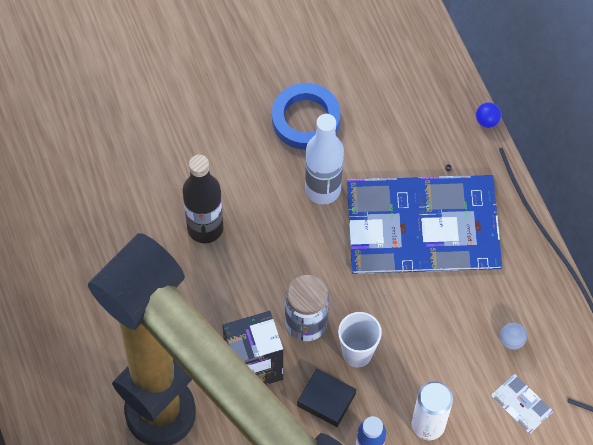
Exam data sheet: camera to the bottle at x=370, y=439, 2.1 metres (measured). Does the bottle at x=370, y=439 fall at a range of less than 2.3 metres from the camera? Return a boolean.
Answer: True
